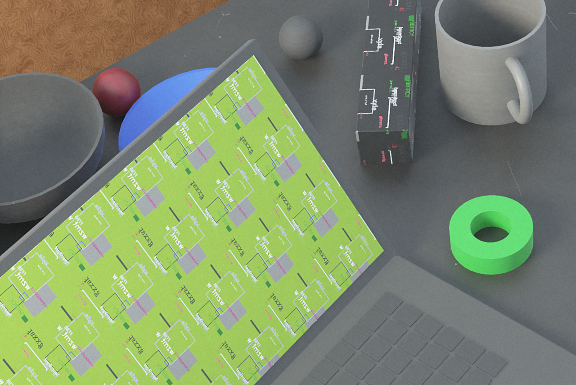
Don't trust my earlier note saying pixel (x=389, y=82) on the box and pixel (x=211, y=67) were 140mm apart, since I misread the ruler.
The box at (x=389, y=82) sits 1164mm from the camera.
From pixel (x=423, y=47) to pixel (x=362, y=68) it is 92mm.
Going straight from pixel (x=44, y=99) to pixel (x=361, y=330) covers 376mm.
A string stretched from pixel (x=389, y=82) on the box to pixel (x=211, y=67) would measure 169mm.
